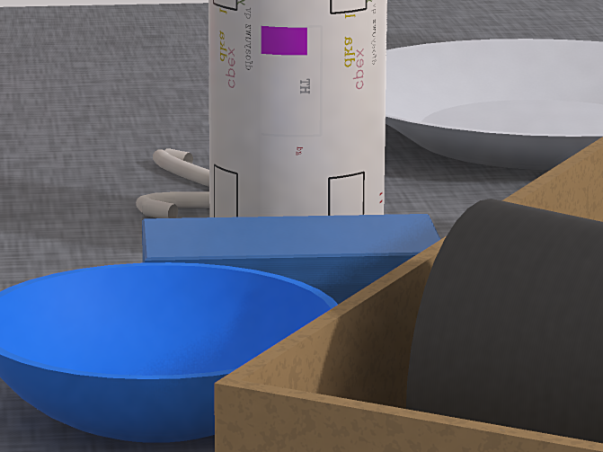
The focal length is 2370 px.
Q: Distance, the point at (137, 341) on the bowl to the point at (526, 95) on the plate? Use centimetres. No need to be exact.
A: About 39 cm.
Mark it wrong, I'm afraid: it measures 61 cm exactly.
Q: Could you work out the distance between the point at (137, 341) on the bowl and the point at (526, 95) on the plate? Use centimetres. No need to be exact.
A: 61 cm.
